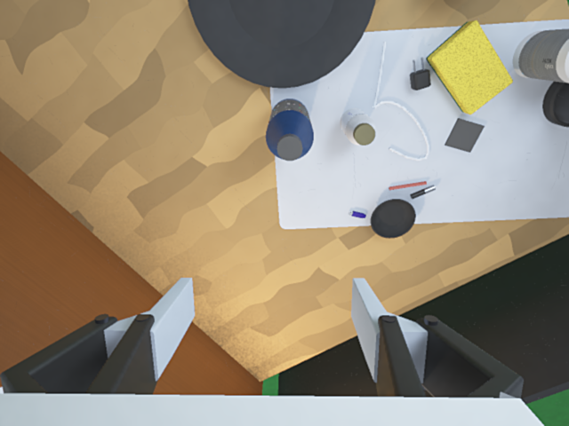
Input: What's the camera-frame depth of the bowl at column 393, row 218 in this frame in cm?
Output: Depth: 63.4 cm.
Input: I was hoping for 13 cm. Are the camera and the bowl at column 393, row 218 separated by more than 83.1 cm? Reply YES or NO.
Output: NO.
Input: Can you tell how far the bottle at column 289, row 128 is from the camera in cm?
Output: Roughly 40.7 cm.
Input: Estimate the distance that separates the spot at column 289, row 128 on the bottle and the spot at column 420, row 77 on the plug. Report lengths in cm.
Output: roughly 24.3 cm
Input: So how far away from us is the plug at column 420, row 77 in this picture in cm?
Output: Its depth is about 50.1 cm.
